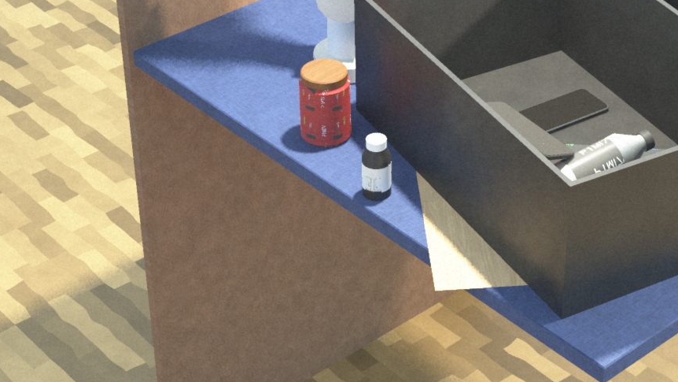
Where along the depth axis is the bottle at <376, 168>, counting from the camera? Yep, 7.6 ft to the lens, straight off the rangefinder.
7.6 ft

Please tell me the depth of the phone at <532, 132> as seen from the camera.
~7.6 ft

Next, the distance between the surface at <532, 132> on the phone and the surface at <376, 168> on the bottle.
~0.7 ft

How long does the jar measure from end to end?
~0.4 ft

